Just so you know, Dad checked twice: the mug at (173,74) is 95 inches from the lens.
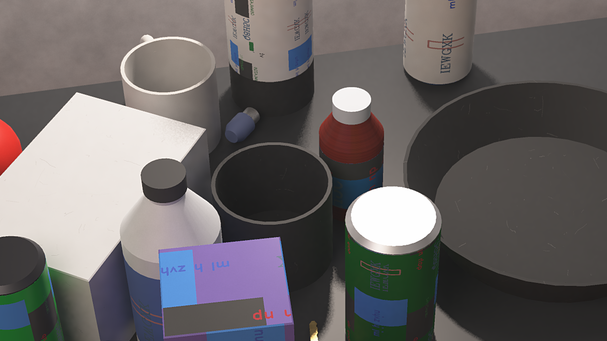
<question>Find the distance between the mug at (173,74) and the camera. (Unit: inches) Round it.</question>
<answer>95 inches, as you mentioned.</answer>
